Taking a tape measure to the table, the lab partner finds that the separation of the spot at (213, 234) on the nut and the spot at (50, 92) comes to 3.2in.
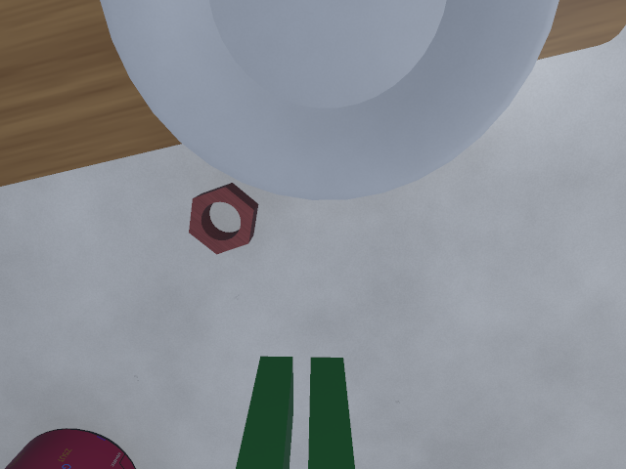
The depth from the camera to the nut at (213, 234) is 6.3in.
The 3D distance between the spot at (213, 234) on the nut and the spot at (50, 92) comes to 3.2in.
